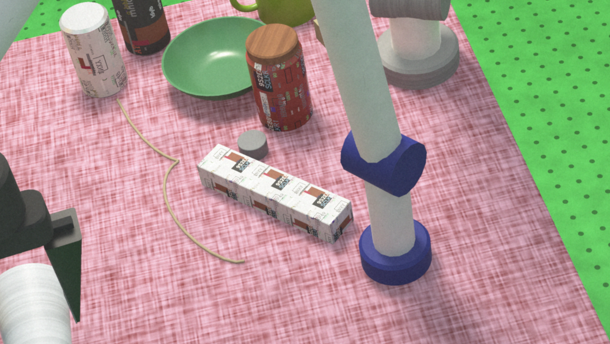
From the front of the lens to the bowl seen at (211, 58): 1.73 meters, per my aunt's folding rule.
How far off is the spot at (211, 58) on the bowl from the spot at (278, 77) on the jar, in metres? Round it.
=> 0.22
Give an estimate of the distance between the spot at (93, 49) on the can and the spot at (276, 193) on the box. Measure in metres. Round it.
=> 0.35
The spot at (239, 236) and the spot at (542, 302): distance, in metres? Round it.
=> 0.37
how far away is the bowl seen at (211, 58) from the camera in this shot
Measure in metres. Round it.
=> 1.73
